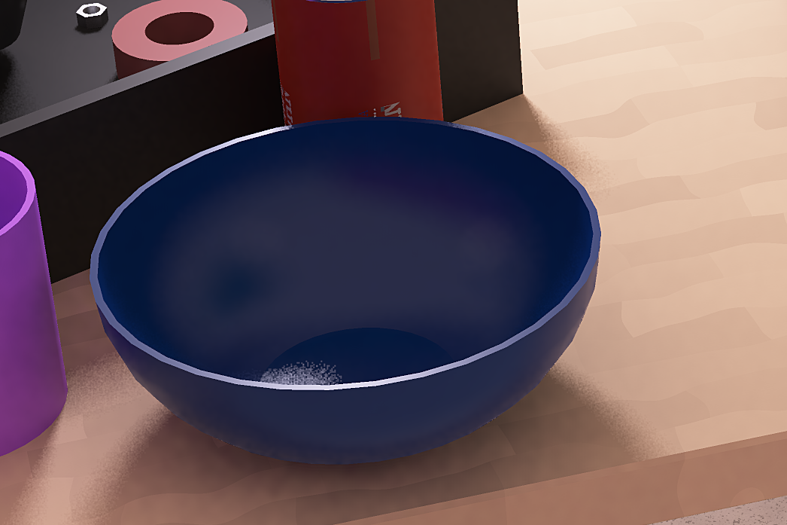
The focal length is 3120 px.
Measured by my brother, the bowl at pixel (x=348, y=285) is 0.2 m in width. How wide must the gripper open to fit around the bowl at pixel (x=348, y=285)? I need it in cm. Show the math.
Actual size ≈ 20.0 cm (given)
No estimate is needed, so the answer is 20.0 cm.
